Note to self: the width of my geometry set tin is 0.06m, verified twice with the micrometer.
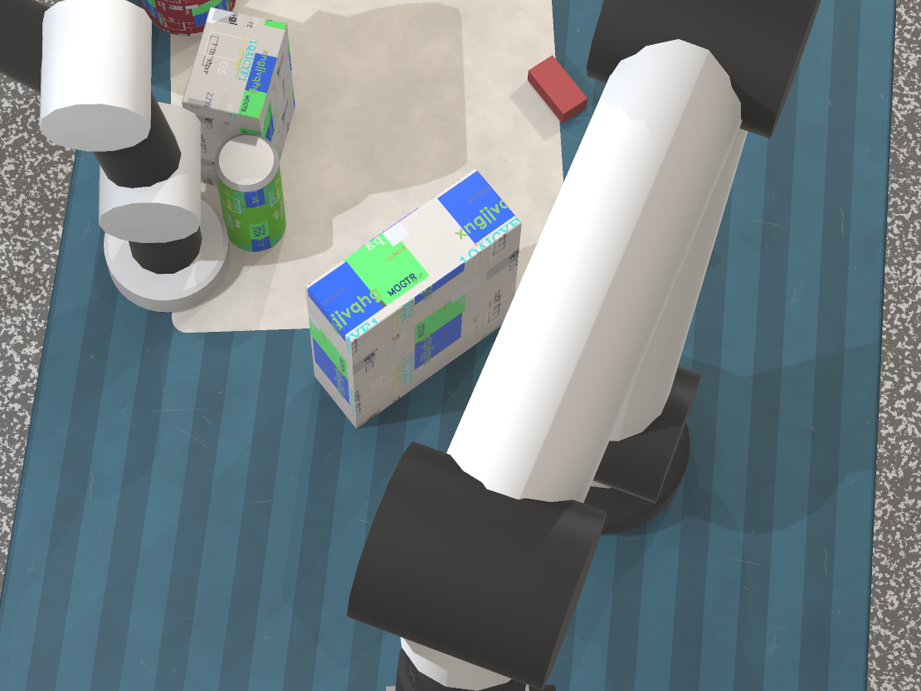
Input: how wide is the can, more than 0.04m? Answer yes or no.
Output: yes
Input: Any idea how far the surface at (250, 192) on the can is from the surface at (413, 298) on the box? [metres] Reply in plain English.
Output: Around 0.2m, point to point.
